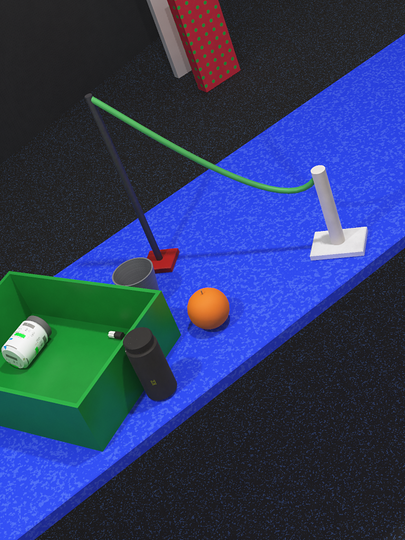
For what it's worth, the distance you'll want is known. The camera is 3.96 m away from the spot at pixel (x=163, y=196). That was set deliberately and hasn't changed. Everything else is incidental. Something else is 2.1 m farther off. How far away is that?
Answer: 6.06 m.
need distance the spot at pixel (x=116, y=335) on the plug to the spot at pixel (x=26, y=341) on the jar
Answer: 0.18 m.
